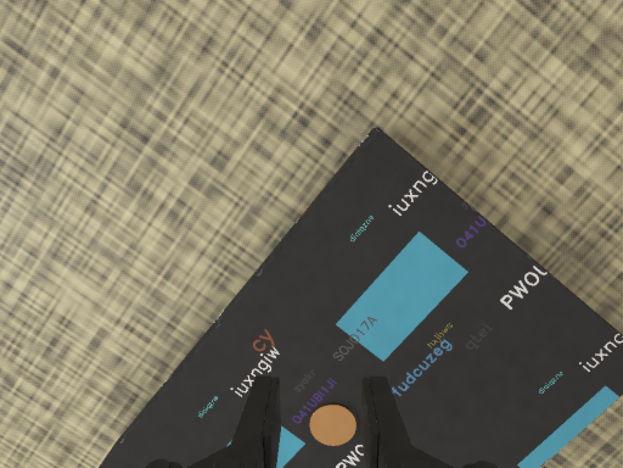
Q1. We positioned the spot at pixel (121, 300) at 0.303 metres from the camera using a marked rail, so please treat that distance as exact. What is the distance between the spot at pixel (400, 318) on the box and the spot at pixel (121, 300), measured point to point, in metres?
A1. About 0.186 metres.

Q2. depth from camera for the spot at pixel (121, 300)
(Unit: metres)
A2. 0.303 metres.

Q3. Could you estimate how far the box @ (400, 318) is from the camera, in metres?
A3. About 0.26 metres.

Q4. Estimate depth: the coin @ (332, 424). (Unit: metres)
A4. About 0.275 metres.

